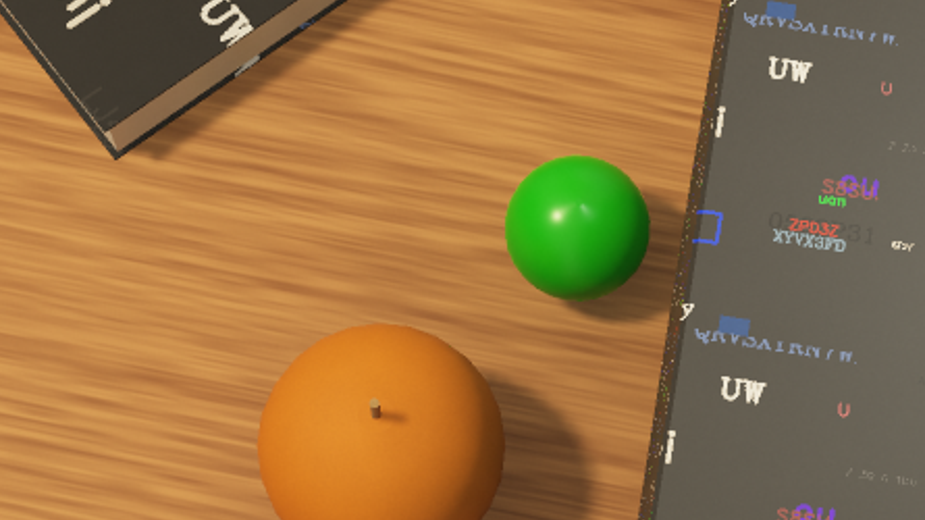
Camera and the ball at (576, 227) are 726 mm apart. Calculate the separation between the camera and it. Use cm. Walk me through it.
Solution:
Depth ≈ 72.6 cm (your figure)
There's nothing to calculate: the depth is 72.6 cm.
